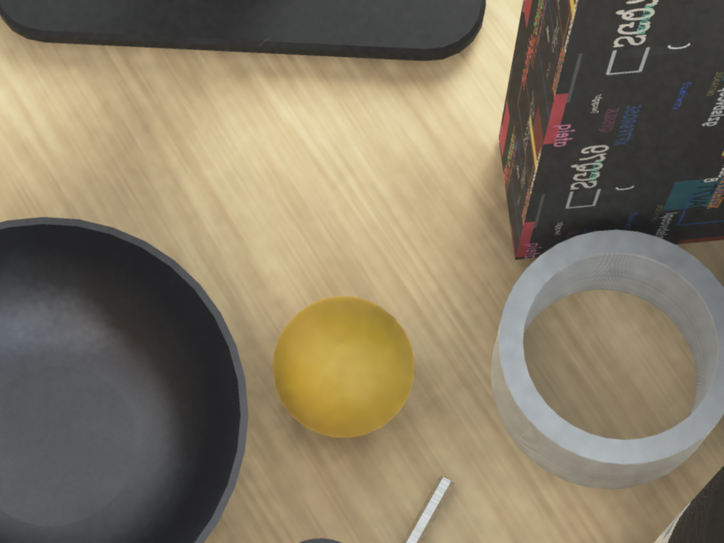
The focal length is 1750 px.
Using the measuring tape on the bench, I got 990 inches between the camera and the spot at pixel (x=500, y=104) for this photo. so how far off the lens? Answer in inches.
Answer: About 30.3 inches, going by the photo. Is 990 inches a typo?
